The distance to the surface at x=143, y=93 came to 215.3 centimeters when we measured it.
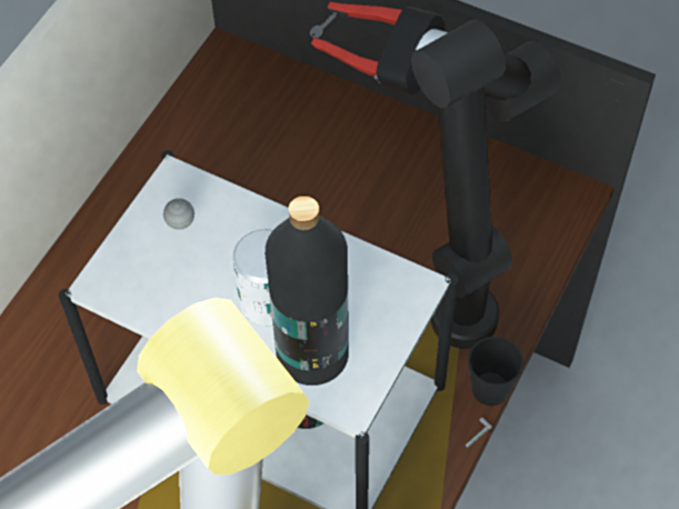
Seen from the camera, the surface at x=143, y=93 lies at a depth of 215.3 centimeters.
